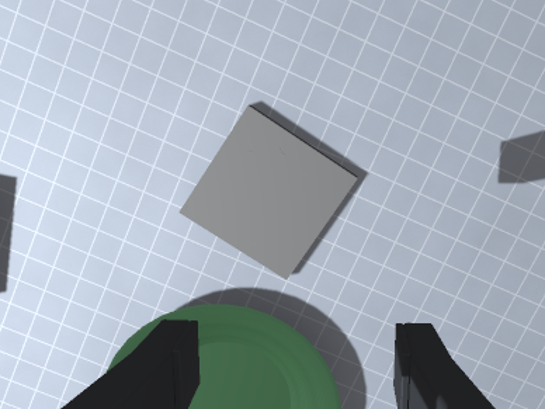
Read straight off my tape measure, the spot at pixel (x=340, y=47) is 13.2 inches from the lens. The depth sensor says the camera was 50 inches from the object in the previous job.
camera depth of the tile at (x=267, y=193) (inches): 14.1
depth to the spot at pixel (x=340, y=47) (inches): 13.2
